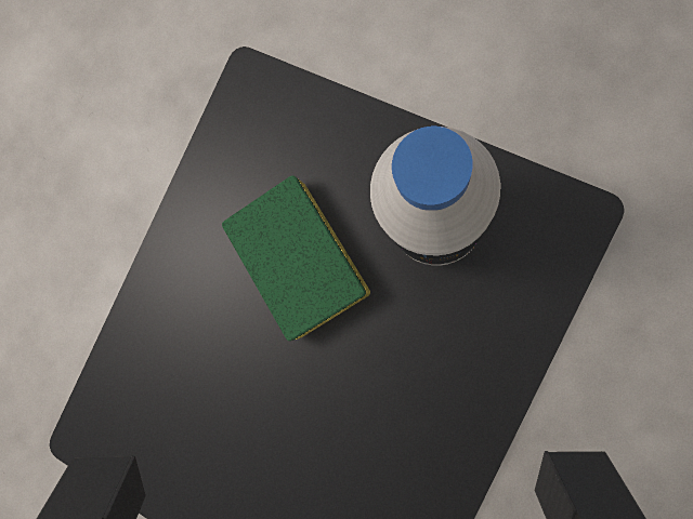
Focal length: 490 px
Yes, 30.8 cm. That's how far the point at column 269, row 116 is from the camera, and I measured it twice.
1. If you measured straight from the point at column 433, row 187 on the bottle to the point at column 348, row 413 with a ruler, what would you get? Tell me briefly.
Straight line: 17 cm.
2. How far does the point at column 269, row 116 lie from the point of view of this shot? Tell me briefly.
30.8 cm, going by the figure you gave.
